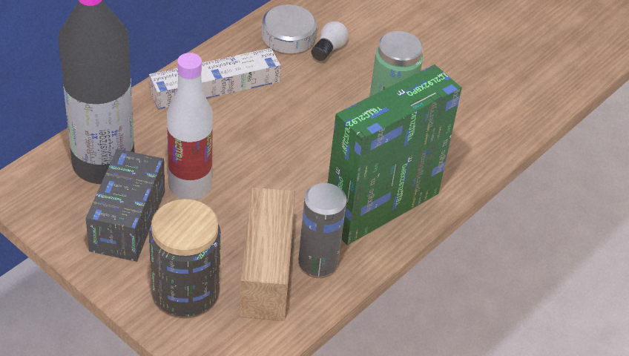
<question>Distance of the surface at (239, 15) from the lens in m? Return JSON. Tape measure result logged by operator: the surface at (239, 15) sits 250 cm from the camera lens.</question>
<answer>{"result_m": 2.5}</answer>
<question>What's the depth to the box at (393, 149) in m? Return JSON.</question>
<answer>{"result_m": 1.52}</answer>
